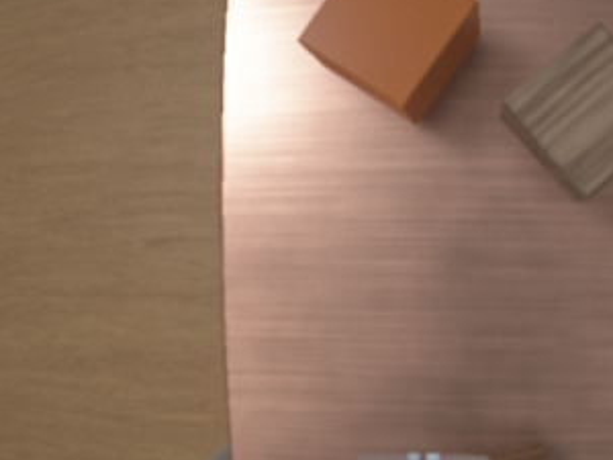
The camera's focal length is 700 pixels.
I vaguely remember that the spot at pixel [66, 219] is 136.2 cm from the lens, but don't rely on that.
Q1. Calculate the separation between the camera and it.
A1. 111.4 cm

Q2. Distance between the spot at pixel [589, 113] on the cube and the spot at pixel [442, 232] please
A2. 6.2 cm

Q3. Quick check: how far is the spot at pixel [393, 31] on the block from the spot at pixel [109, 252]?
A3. 97.6 cm

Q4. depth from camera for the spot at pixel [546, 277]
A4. 20.5 cm

